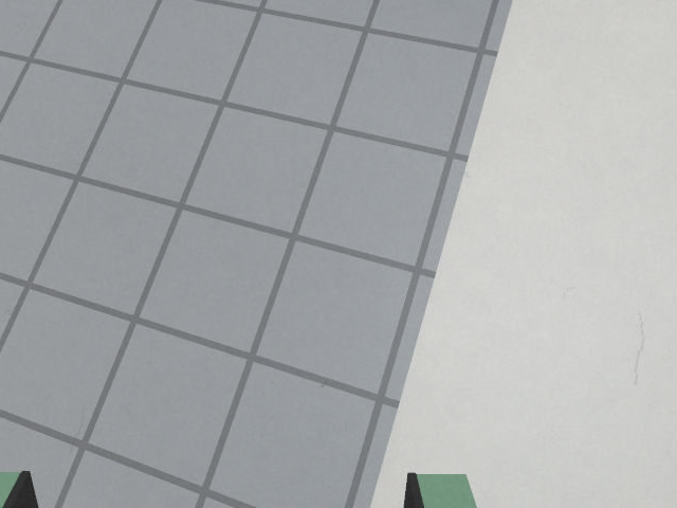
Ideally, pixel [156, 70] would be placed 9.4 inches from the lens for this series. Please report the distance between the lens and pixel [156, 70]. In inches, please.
7.8 inches

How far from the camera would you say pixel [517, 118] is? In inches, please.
7.2 inches

